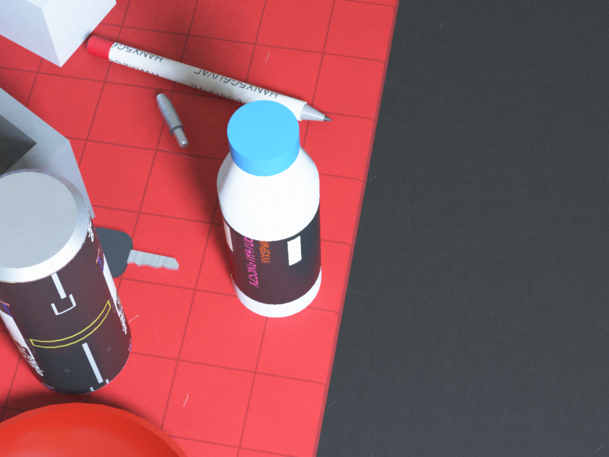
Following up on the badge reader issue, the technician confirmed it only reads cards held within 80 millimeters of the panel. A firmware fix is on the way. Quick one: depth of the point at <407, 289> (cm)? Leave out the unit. 137.9
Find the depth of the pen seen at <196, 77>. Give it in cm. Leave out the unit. 70.2
